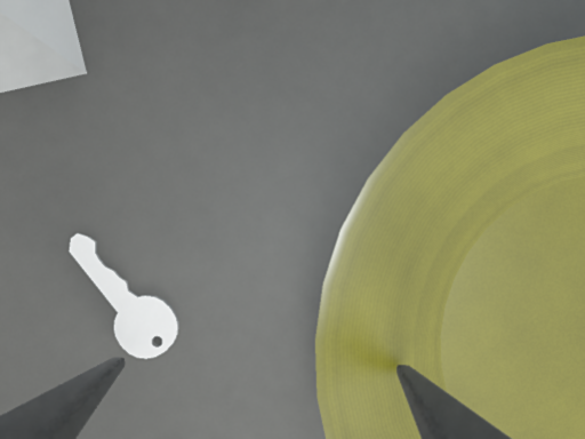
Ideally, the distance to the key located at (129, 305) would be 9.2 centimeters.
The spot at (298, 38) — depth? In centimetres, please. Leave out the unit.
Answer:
15.2
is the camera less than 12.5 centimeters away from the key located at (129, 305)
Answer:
No.
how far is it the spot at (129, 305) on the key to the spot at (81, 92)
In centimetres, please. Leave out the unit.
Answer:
7.4
